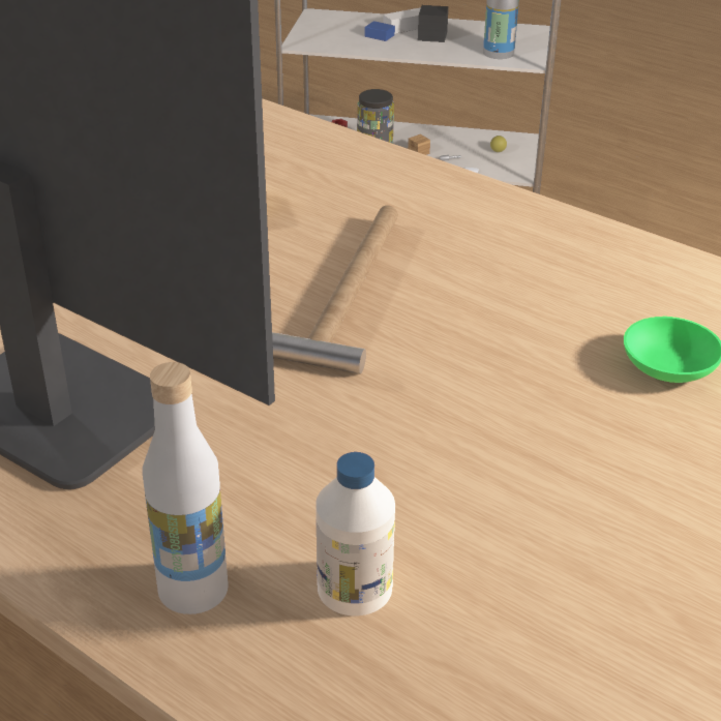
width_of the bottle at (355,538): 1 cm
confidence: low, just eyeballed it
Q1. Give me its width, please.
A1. 6.2 cm

